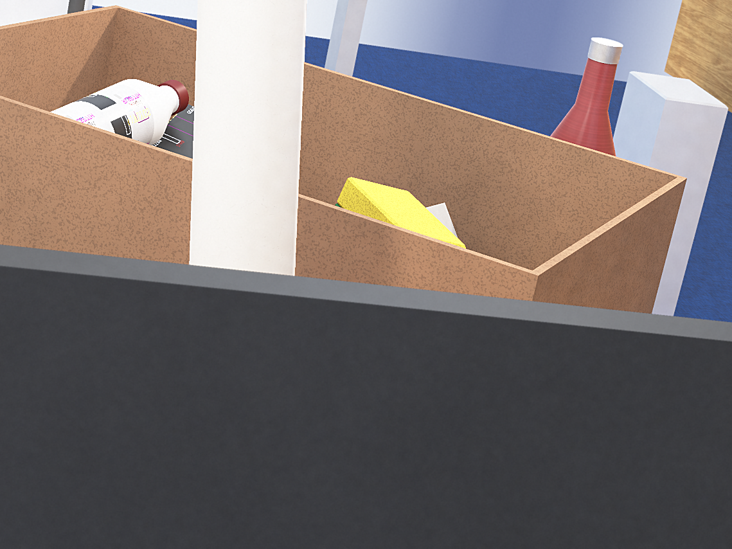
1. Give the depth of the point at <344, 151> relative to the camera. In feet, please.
6.2
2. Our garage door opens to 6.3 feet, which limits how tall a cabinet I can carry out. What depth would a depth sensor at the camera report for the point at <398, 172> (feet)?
6.1
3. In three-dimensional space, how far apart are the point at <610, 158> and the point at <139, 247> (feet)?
1.5
